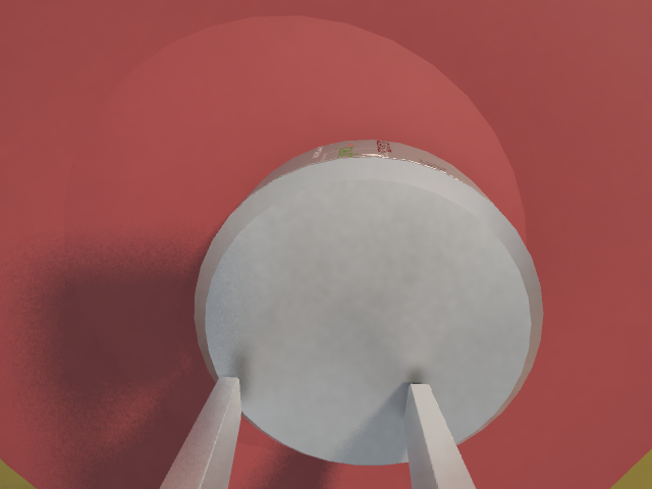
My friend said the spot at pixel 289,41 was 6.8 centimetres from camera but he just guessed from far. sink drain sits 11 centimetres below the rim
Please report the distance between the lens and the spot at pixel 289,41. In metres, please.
0.128 m
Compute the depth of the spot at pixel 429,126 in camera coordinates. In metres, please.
0.133 m
